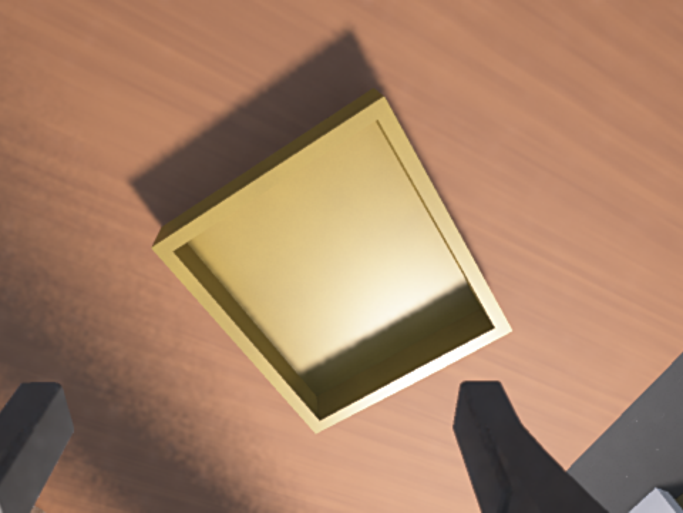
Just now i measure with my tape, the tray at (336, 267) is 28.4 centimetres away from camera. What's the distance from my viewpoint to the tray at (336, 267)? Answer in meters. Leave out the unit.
0.284
